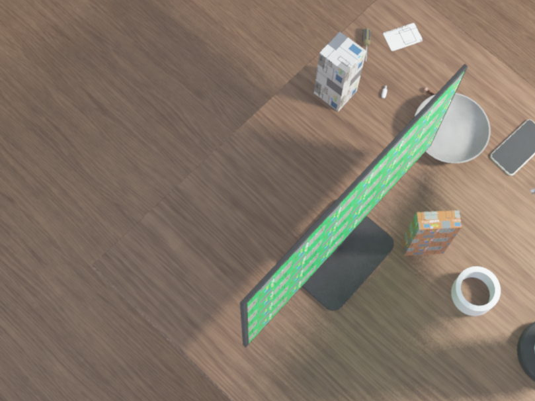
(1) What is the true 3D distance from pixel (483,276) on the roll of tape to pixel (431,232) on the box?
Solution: Around 21 cm, point to point.
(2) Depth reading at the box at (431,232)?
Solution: Depth: 181 cm.
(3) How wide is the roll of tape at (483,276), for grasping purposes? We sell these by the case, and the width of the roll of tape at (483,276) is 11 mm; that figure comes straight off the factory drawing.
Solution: 11 mm can't be right. It looks like about 11 cm.
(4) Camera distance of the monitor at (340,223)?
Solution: Maybe 165 cm.
